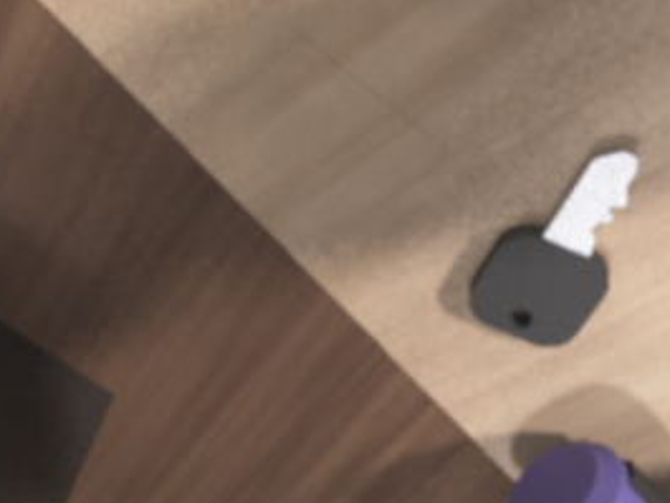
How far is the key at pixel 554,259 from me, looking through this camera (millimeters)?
180

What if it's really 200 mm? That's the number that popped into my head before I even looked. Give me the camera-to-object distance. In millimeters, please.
180

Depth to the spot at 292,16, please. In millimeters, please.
167

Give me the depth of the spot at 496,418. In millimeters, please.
206

